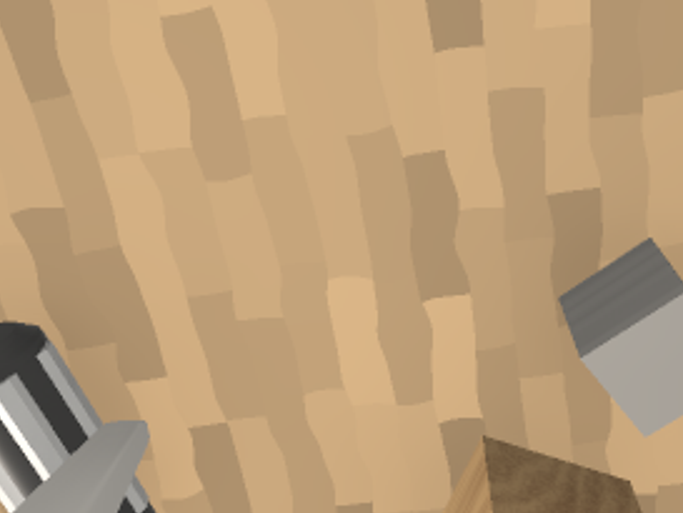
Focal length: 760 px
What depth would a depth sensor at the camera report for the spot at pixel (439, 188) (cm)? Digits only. 13.3
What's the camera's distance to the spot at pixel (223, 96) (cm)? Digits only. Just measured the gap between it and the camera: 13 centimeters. 13
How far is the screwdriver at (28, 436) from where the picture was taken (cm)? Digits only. 14
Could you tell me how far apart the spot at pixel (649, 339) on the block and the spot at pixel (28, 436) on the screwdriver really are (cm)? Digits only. 10.6
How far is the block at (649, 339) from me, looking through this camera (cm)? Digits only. 12
